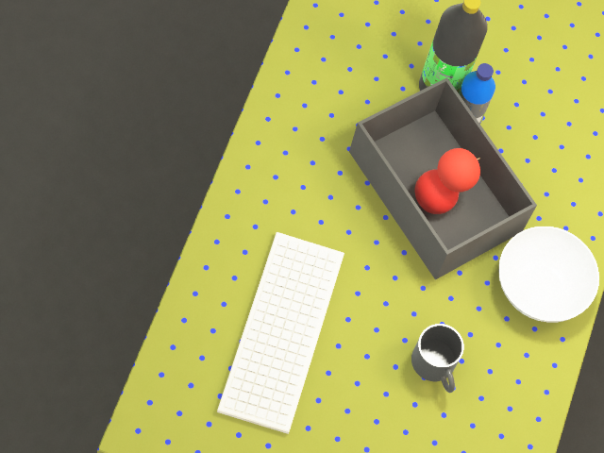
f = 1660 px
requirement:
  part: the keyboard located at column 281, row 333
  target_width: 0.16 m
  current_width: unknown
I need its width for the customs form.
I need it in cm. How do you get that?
Distance ≈ 295.4 cm
Opposite edges: (246, 322), (315, 343)
Apparent size = √((315 - 246)² + (343 - 322)²) = 72 px
Actual size = distance · apparent size / focal length = 295.4 · 72 / 1660 = 12.8 cm
